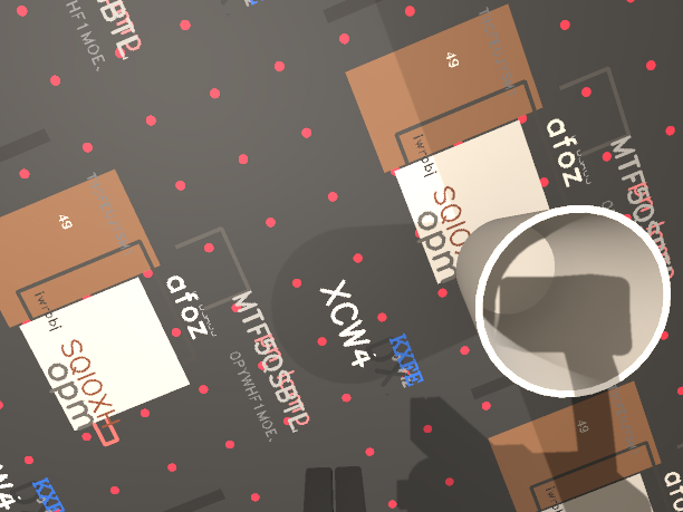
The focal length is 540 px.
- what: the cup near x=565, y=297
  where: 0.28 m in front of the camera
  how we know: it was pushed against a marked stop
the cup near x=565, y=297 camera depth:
0.28 m.
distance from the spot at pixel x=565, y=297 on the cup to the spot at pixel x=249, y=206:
0.17 m.
